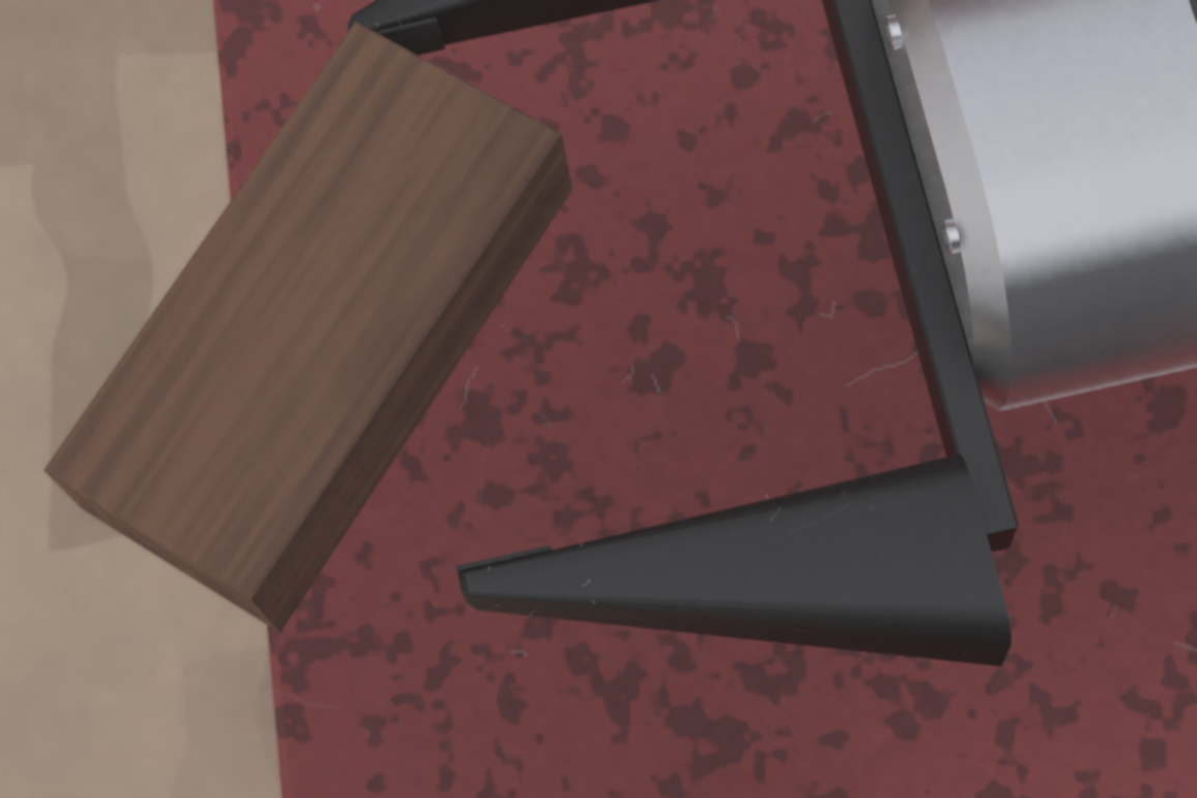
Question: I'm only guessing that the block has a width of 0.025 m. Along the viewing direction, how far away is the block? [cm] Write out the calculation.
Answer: Actual size ≈ 4.4 cm
Edges: (202, 241), (436, 396)
Size in the image = √((436 - 202)² + (396 - 241)²) = 281 px
Focal length ≈ 2450 px
Depth = focal length × actual size / size in the image = 2450 × 4.4 / 281 = 38.4 cm
